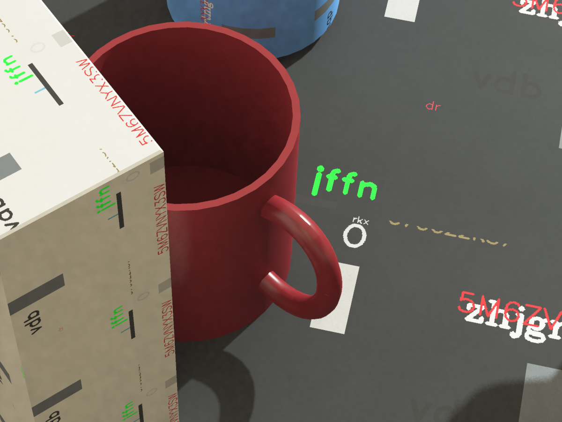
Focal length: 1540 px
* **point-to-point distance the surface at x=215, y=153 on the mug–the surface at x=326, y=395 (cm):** 12.2
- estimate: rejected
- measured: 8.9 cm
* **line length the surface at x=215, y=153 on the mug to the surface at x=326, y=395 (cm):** 8.9
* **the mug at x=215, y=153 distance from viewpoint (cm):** 50
